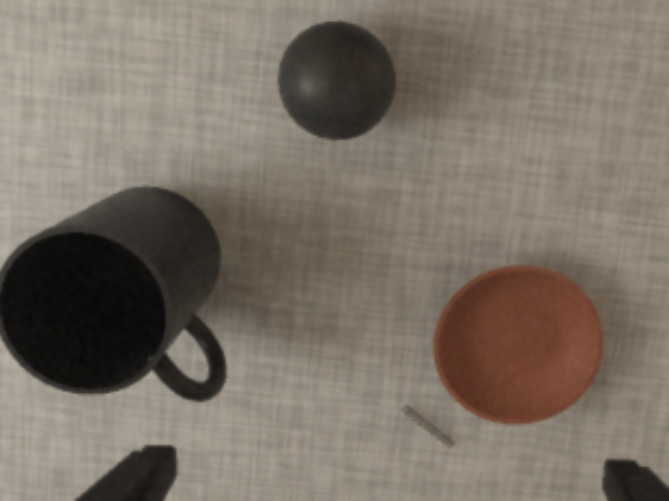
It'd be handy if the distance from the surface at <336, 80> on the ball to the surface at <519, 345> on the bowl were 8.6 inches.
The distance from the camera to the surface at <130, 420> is 18.6 inches.
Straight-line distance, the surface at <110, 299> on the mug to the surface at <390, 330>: 6.5 inches.
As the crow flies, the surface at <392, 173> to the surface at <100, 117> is 6.6 inches.
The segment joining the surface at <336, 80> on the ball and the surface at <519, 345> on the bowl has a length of 7.7 inches.
